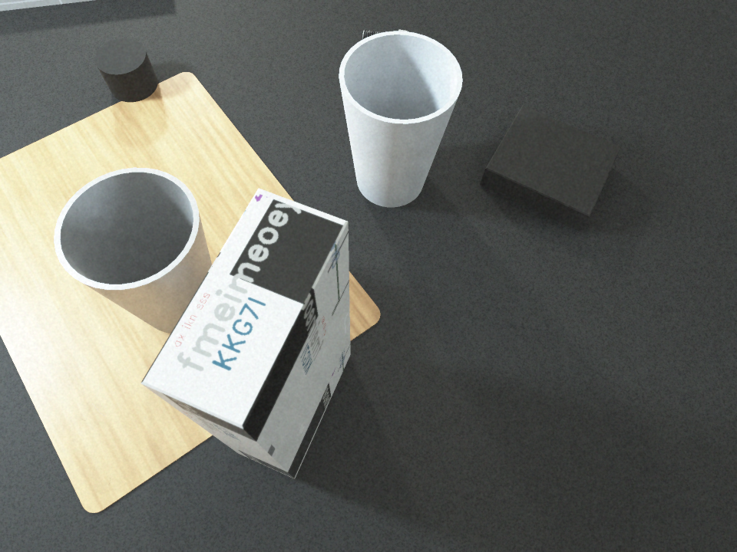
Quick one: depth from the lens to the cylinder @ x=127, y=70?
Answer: Around 42.2cm.
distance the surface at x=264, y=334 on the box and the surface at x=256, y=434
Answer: Around 3.7cm.
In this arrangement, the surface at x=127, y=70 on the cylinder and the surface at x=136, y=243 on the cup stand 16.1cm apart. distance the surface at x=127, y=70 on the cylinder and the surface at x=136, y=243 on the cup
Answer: 16.1cm.
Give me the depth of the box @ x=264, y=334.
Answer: Around 18.7cm.
